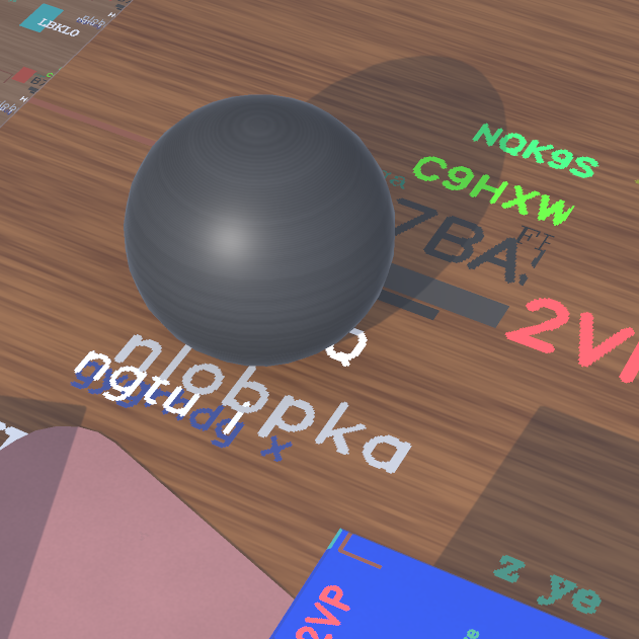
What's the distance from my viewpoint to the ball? Somewhere near 0.352m.
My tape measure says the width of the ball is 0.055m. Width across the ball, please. I'll go with the given 0.055m.
